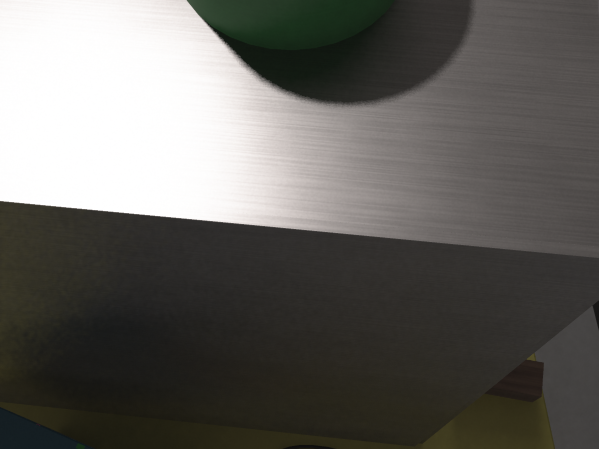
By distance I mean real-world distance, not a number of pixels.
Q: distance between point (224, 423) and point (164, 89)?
521 mm
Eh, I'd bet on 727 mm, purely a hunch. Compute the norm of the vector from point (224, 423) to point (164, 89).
521 mm
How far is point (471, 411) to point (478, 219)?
551 mm
